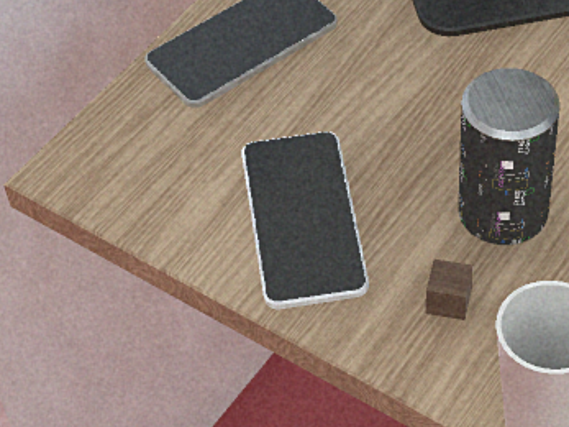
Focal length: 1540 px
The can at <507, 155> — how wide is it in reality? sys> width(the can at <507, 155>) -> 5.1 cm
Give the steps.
Real span = 5.1 cm (from the question)
So the width is 5.1 cm.
